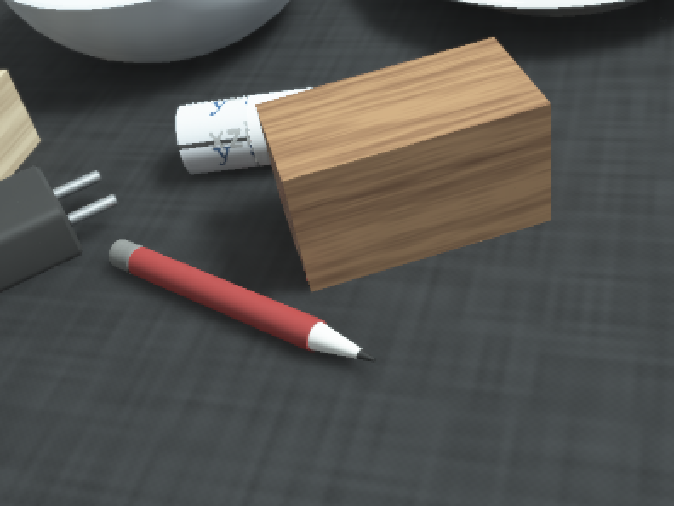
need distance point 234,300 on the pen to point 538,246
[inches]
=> 3.8
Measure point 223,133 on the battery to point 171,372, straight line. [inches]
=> 3.8
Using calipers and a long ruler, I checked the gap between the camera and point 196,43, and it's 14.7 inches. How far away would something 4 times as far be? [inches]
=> 58.8
